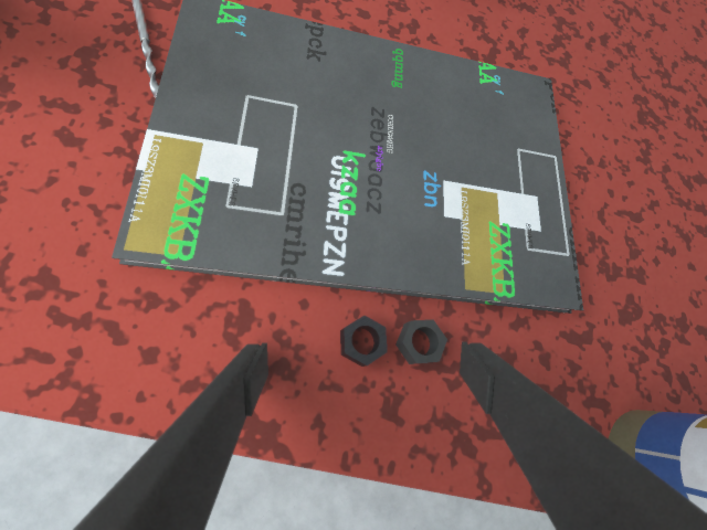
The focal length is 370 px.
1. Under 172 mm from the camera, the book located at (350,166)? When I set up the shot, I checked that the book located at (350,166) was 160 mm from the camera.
yes
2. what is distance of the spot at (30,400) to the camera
118 mm
